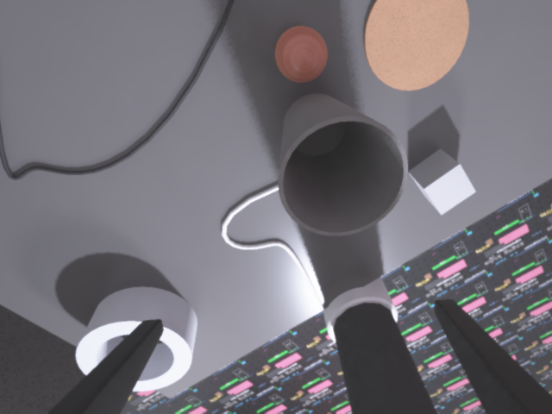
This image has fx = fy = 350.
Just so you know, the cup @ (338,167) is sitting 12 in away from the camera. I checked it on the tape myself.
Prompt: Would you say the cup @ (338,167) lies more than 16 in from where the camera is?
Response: no

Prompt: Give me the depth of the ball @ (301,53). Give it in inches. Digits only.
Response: 9.9

